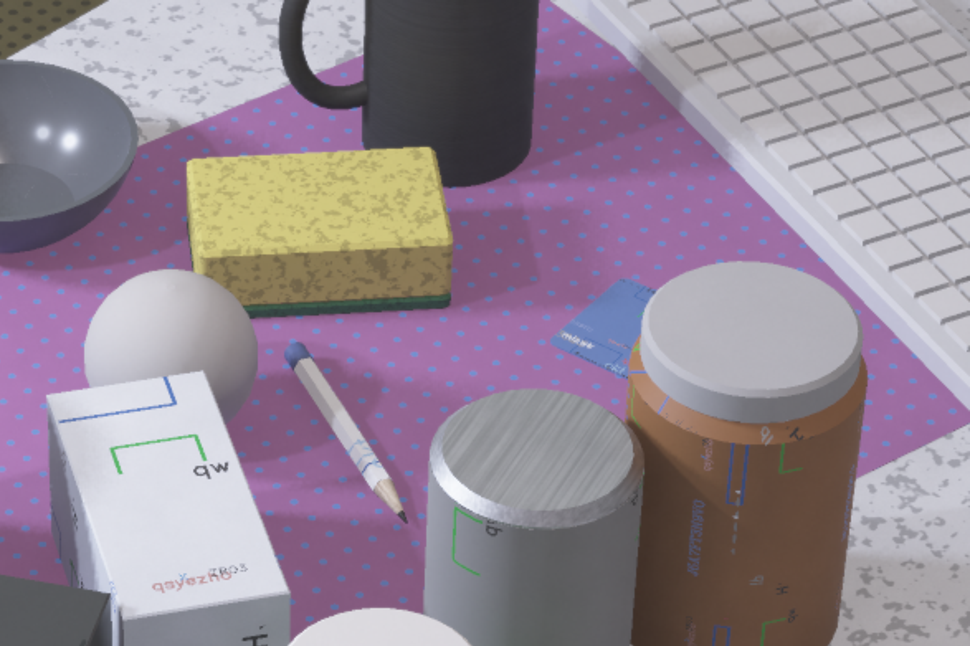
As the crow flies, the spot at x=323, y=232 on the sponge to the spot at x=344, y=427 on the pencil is 0.09 meters.
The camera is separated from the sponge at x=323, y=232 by 1.72 meters.
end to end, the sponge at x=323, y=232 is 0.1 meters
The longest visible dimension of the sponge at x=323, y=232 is 0.1 meters.
